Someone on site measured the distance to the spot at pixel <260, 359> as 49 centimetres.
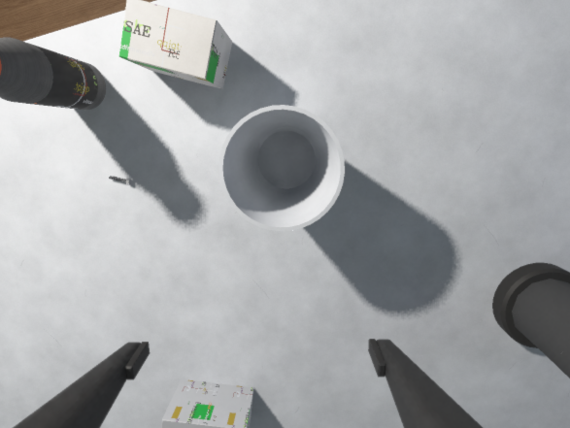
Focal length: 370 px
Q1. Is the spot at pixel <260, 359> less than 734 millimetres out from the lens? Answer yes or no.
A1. yes

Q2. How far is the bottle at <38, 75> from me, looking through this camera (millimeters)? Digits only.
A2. 315

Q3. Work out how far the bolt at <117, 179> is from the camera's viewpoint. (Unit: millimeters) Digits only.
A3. 439

